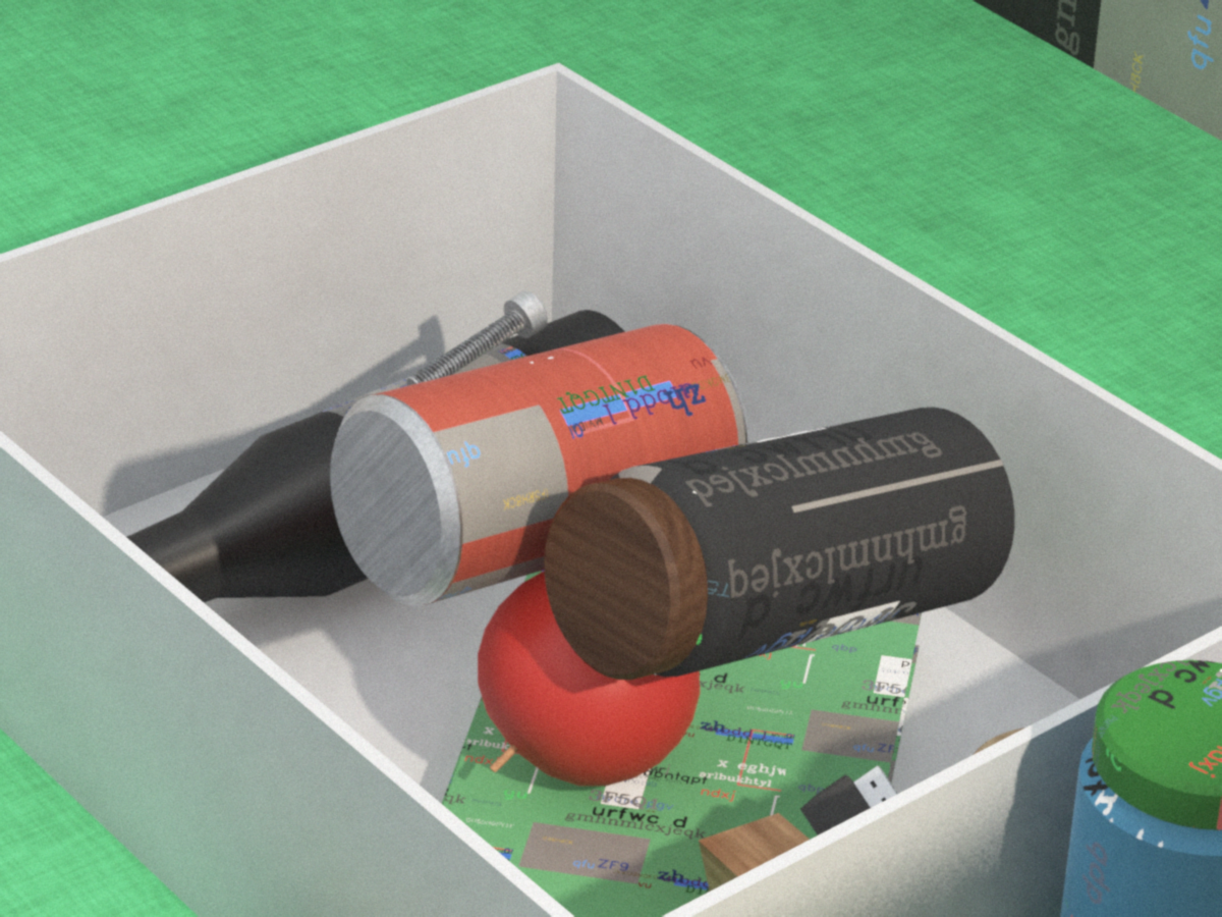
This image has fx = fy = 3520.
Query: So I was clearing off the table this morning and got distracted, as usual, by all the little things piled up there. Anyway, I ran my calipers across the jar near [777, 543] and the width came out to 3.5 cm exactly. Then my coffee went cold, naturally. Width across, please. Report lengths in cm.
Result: 3.5 cm
